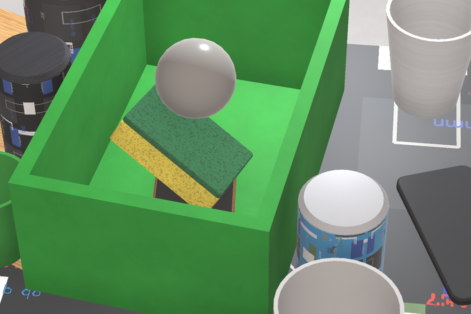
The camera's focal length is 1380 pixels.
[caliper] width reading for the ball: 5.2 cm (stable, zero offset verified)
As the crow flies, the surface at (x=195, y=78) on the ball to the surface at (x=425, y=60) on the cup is 17.4 cm.
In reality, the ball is 5.2 cm wide.
